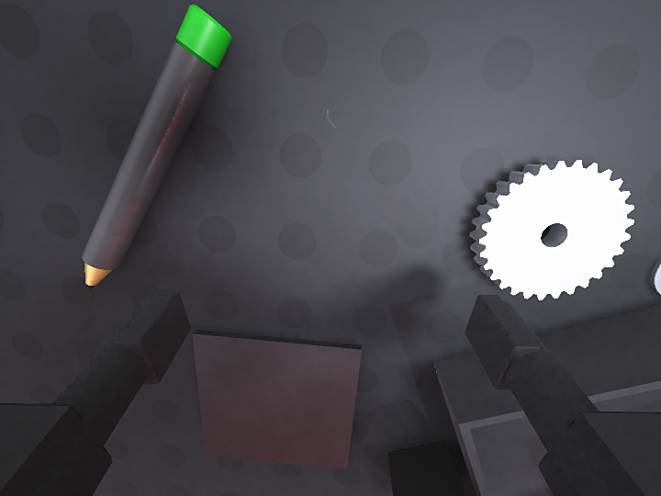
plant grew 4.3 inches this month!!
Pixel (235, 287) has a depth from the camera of 5 inches.
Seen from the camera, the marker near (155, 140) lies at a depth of 4 inches.
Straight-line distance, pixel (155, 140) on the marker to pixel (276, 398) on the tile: 5 inches.
